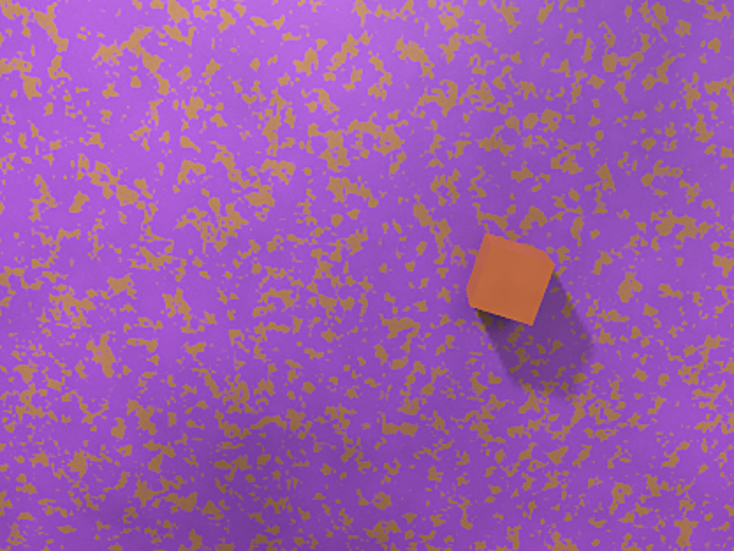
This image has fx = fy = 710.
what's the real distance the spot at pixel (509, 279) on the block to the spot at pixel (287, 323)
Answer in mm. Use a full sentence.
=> Measured point to point, the spot at pixel (509, 279) on the block and the spot at pixel (287, 323) are 101 mm apart.
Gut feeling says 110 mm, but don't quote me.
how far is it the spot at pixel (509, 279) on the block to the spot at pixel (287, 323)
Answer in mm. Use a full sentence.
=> The Euclidean distance from the spot at pixel (509, 279) on the block to the spot at pixel (287, 323) measures 101 mm.
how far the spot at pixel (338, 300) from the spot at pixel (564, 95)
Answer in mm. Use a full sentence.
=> Between the spot at pixel (338, 300) and the spot at pixel (564, 95), the distance is 127 mm.
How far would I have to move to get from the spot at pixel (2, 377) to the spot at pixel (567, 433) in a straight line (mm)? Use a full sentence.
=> The direct distance between the spot at pixel (2, 377) and the spot at pixel (567, 433) works out to 259 mm.
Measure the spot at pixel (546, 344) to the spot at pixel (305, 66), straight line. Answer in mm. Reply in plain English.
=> Straight-line distance, the spot at pixel (546, 344) to the spot at pixel (305, 66): 157 mm.
